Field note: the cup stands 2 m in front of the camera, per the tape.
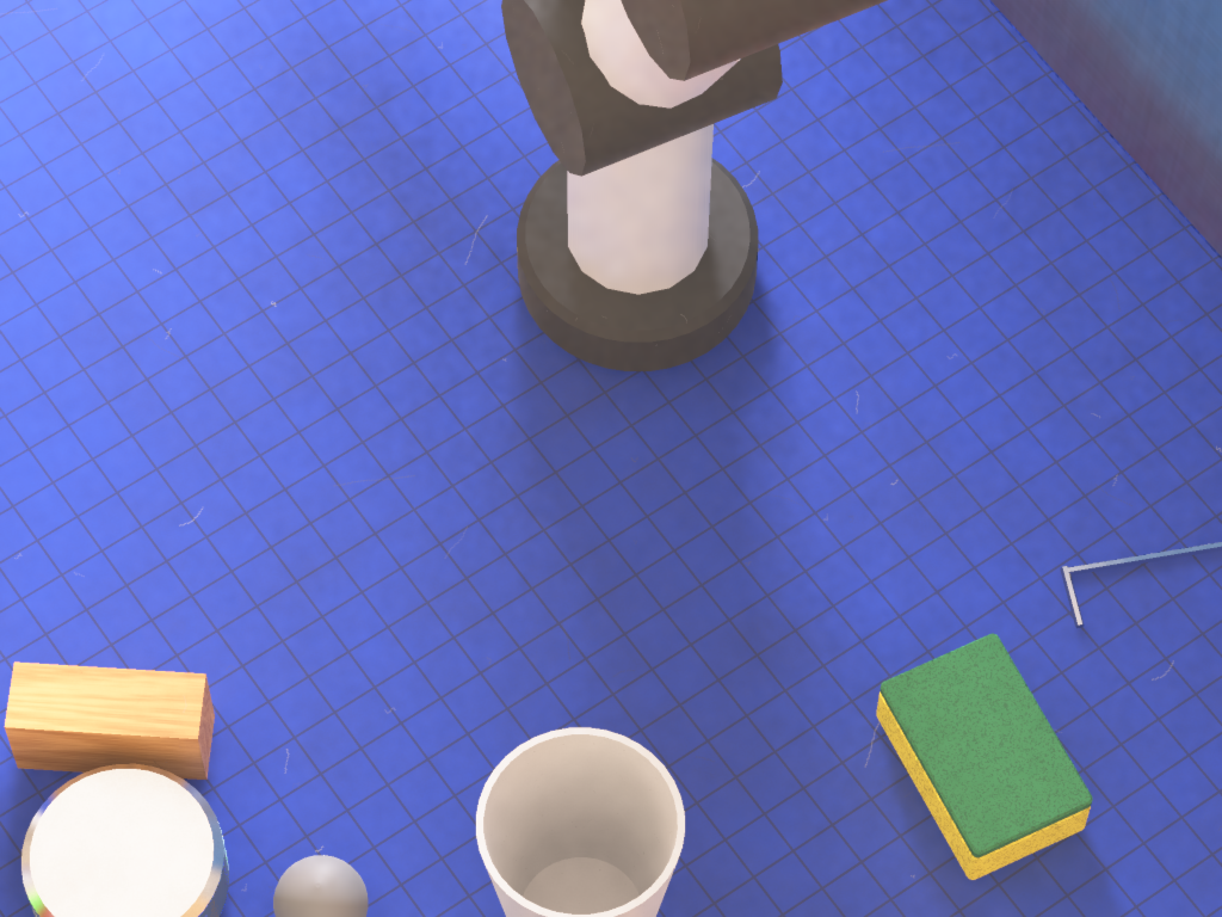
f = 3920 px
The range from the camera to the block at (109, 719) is 2 m.
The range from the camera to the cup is 2 m.
